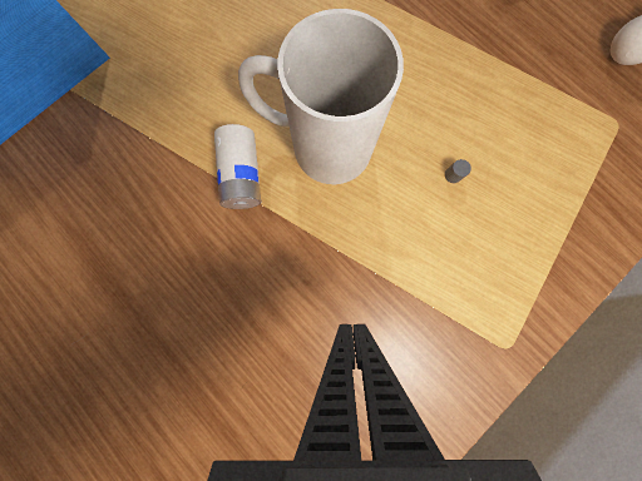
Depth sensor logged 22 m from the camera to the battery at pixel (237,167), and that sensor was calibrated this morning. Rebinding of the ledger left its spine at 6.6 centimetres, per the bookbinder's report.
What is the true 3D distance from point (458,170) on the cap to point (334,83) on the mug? Approximately 12.3 centimetres.
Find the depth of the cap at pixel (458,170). Approximately 23.6 centimetres.
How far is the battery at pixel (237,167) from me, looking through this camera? About 22 centimetres, going by the photo. Is 22 m a typo?
